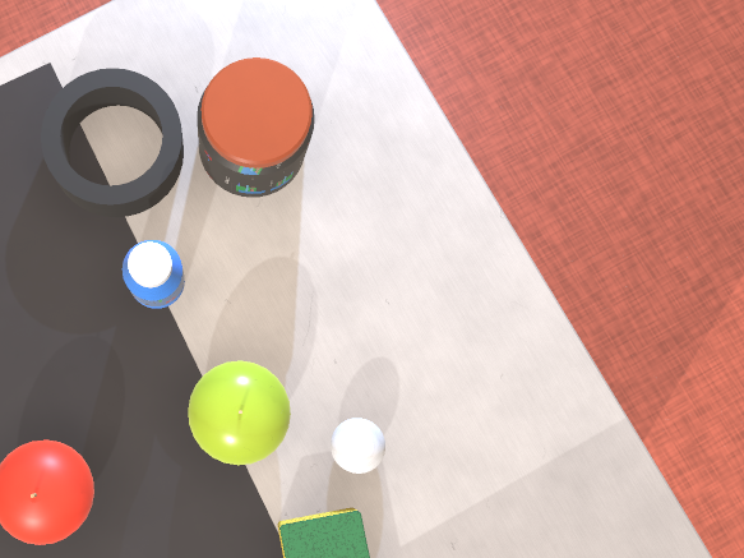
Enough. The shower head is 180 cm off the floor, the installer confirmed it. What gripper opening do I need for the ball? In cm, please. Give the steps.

Distance from the camera ≈ 74.8 cm
Edges: (338, 426), (377, 464)
Apparent size = sqrt((377 - 338)^2 + (464 - 426)^2) = 54 px
Focal length ≈ 1040 px
Physical size = distance from the camera * apparent size / focal length = 74.8 * 54 / 1040 = 3.9 cm
